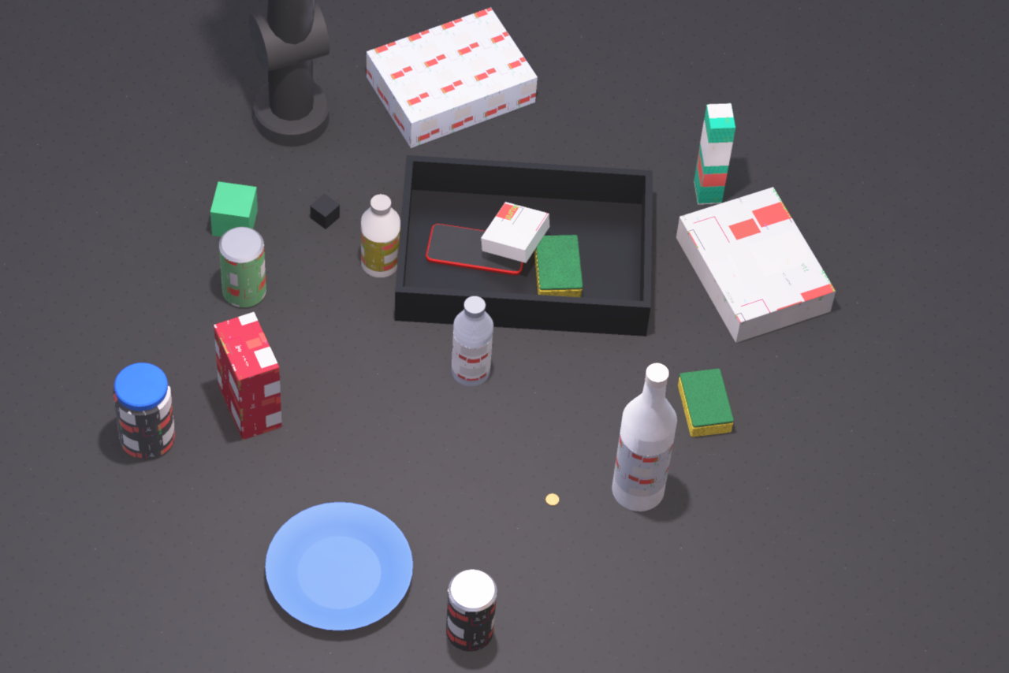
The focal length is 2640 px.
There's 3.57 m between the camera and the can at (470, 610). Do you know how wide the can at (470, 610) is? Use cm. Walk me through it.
Distance = 357.0 cm, as given
Opposite edges: (447, 609), (494, 611)
Size in the image = √((494 − 447)² + (611 − 609)²) = 47 px
True size = distance × size in the image ÷ focal length = 357.0 × 47 ÷ 2640 = 6.4 cm
